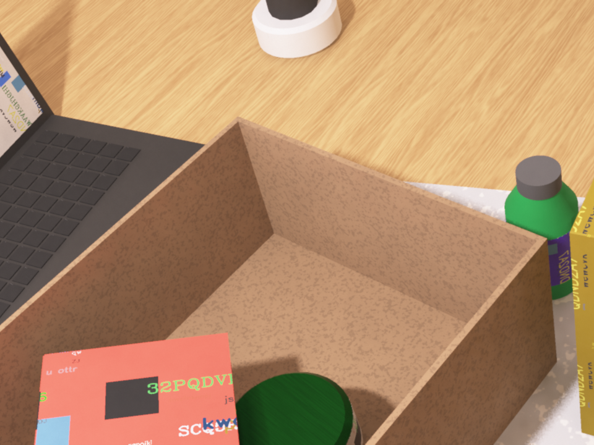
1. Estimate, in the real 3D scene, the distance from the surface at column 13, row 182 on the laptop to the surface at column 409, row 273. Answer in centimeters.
approx. 39.9 cm
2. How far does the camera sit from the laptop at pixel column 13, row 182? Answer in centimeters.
approx. 99.5 cm
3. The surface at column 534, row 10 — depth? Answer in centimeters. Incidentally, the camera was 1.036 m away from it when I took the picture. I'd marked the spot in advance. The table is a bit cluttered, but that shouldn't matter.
103.6 cm
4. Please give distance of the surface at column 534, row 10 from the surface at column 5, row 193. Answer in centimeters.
approx. 51.4 cm
